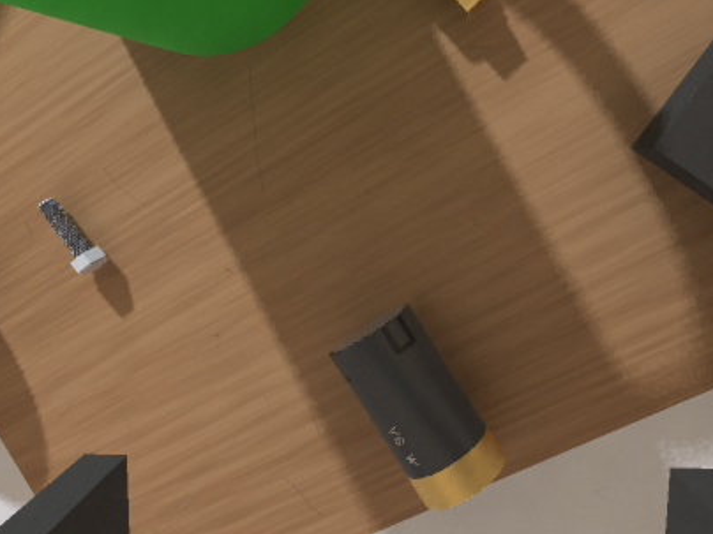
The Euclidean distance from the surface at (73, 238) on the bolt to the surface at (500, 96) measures 5.2 inches.
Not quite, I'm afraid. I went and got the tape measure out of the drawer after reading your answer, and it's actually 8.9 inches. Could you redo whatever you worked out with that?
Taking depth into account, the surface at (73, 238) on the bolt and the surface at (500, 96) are 8.9 inches apart.
